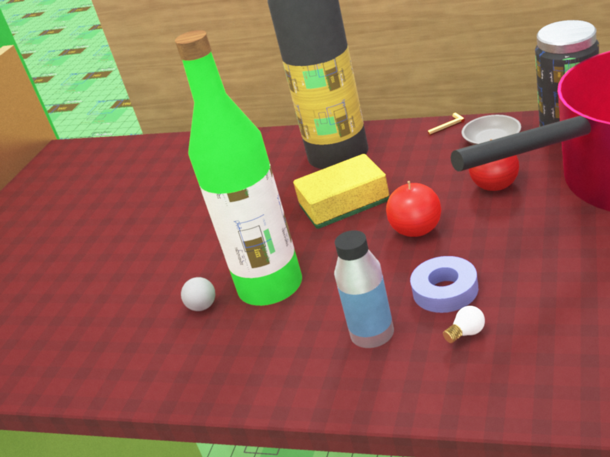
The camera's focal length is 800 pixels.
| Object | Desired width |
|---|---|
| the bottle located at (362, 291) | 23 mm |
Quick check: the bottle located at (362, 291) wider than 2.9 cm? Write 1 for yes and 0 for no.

1

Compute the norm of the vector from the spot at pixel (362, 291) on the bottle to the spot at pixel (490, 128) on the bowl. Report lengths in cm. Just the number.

43.5

